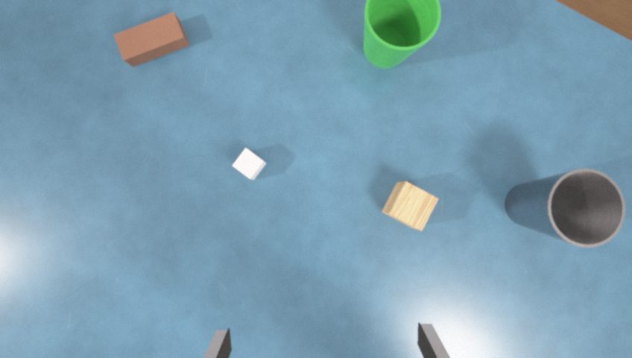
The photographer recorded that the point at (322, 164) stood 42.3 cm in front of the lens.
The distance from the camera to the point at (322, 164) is 42.3 cm.
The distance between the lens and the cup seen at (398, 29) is 42.6 cm.
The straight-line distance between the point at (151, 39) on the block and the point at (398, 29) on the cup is 30.9 cm.
